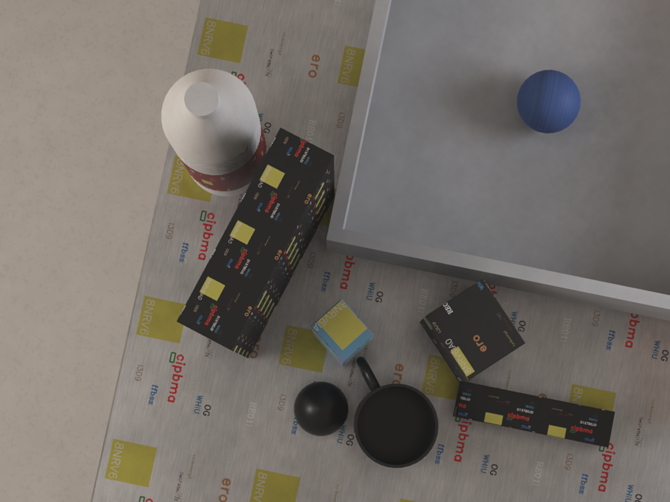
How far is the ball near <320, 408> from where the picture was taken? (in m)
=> 1.56 m
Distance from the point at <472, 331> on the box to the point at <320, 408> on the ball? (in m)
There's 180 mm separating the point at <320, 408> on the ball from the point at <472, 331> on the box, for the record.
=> 0.18 m
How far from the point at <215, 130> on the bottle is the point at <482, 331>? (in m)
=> 0.34 m
